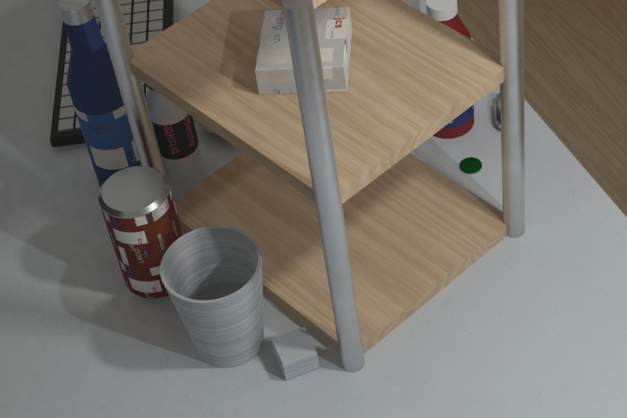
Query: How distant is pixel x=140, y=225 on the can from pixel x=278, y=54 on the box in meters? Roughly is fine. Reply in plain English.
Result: From pixel x=278, y=54 on the box to pixel x=140, y=225 on the can it is 0.21 m.
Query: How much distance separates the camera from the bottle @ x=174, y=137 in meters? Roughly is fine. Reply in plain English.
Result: The z-distance from the camera to the bottle @ x=174, y=137 is 1.38 m.
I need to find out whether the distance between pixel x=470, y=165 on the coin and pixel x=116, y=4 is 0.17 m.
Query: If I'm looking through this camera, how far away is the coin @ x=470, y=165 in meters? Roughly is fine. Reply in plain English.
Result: The camera is separated from the coin @ x=470, y=165 by 1.39 m.
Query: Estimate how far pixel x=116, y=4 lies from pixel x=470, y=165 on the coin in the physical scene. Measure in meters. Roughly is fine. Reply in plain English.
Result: Measured in 3D, the distance from pixel x=470, y=165 on the coin to pixel x=116, y=4 is 0.41 m.
